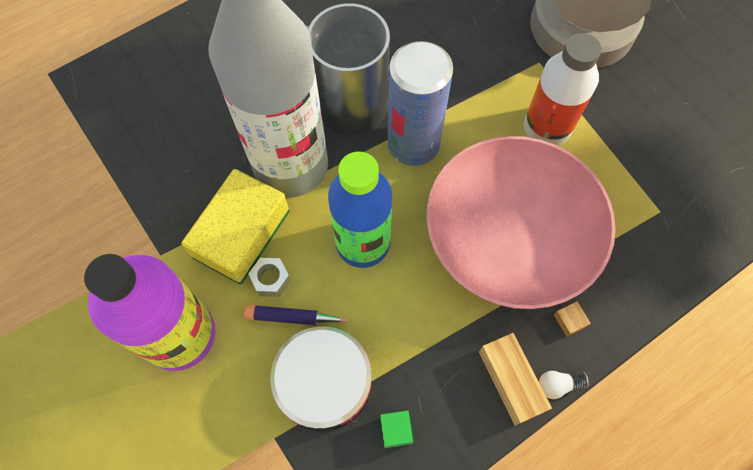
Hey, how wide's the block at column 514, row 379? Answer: 34 mm
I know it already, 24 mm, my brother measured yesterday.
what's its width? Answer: 24 mm
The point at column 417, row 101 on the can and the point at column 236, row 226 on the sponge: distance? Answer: 141 mm
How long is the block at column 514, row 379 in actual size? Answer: 49 mm
